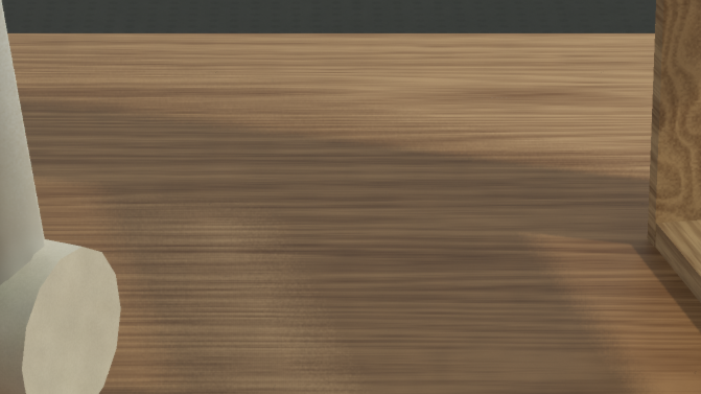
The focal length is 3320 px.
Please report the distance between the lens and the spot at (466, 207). 1.8 meters
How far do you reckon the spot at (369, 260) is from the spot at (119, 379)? 0.2 meters
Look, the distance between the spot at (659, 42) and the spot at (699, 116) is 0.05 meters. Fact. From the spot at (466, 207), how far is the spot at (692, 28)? 0.19 meters
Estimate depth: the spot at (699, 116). 1.89 meters
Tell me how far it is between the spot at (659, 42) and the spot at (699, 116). 0.05 meters
